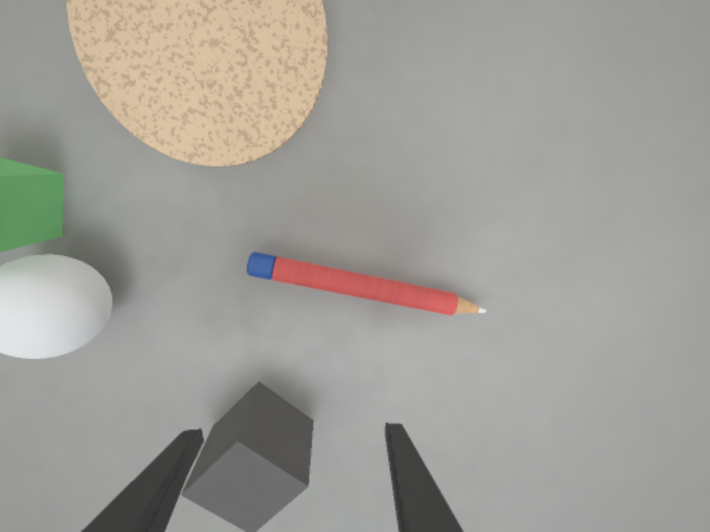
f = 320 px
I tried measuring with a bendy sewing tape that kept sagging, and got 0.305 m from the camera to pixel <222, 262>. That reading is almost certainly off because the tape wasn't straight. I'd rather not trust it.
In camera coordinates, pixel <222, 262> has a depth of 0.145 m.
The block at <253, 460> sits 0.132 m from the camera.
